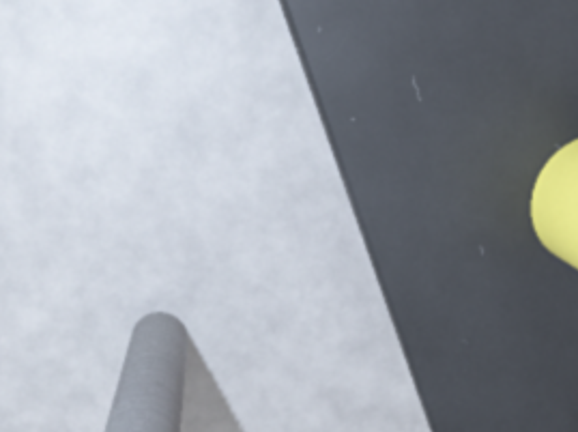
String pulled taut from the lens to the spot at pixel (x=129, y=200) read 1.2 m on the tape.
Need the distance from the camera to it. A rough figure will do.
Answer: It's 1.2 m away.
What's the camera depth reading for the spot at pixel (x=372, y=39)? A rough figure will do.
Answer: Depth: 0.46 m.
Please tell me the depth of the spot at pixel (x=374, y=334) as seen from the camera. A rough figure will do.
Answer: That's 1.28 m.
